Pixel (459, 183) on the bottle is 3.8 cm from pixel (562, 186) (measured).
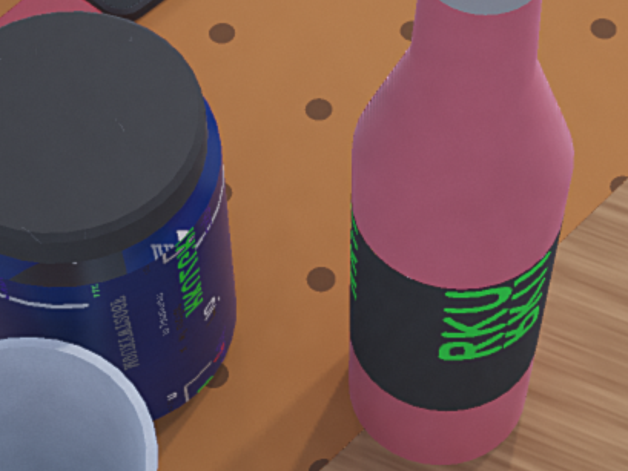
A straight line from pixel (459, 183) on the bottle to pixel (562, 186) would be 3.8 cm long.
